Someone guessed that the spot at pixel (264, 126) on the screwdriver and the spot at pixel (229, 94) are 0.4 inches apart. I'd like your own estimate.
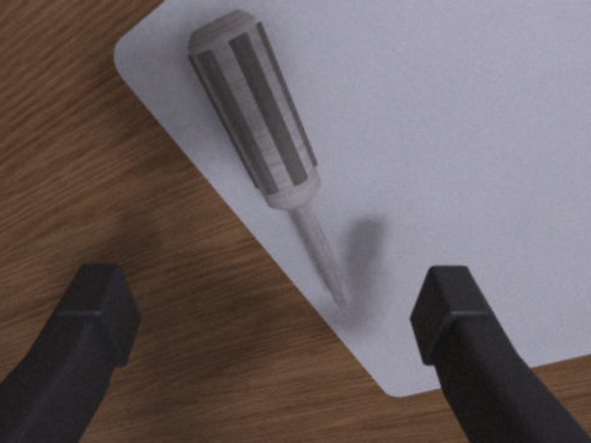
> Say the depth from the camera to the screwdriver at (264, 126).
4.5 inches.
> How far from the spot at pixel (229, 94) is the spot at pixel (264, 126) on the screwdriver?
0.5 inches.
